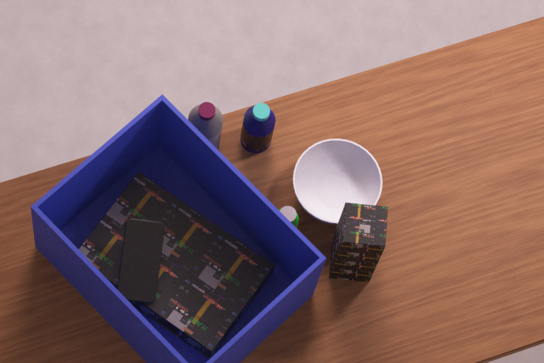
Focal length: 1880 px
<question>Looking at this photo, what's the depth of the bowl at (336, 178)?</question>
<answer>about 3.42 meters</answer>
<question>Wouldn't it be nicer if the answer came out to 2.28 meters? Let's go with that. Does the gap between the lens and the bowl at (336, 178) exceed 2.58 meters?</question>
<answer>yes</answer>
